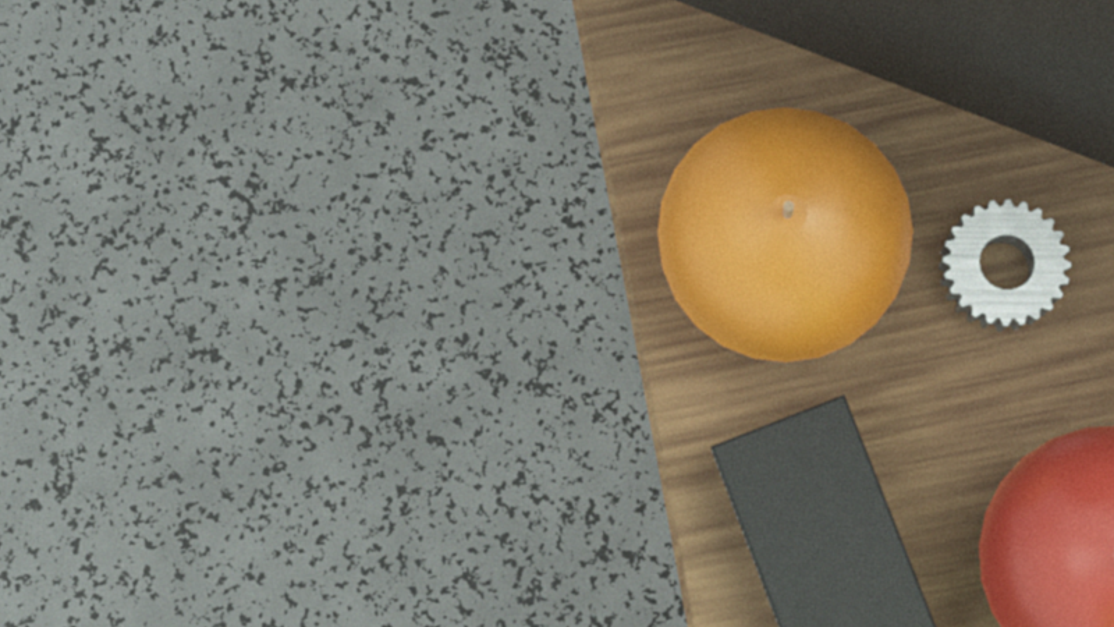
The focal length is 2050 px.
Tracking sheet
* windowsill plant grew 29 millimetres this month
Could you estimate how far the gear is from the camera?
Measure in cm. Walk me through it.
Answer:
True size ~ 3.2 cm
Endpoints: (955, 227), (1052, 303)
Size in pixels = sqrt((1052 - 955)**2 + (303 - 227)**2) = 123 px
Depth = focal length * true size / size in pixels = 2050 * 3.2 / 123 = 53.3 cm
